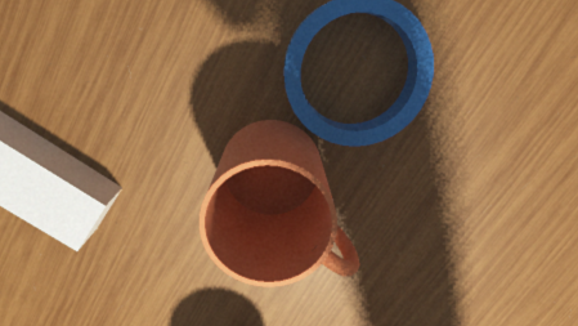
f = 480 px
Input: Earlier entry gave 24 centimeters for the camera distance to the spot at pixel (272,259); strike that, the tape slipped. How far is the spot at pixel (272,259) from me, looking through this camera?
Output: ~30 centimeters
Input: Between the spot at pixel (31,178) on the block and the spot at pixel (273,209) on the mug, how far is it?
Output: ~17 centimeters
